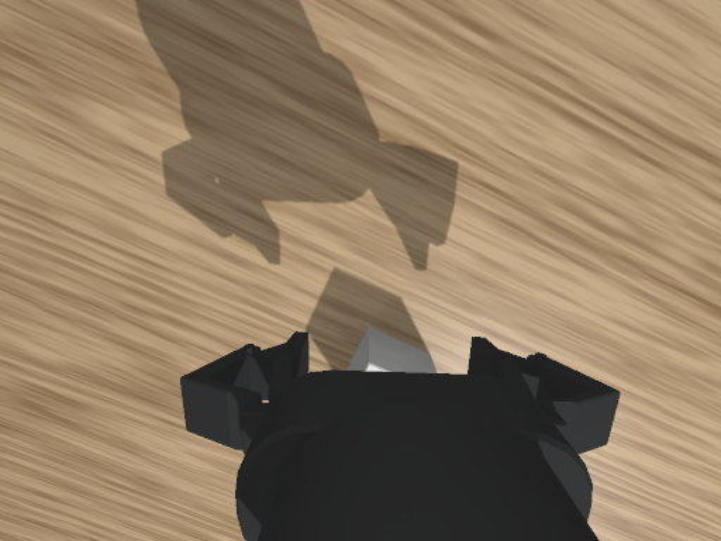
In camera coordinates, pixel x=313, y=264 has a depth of 7.8 inches.
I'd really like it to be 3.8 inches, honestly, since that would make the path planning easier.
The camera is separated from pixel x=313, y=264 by 7.8 inches.
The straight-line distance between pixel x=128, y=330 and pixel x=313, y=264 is 5.1 inches.
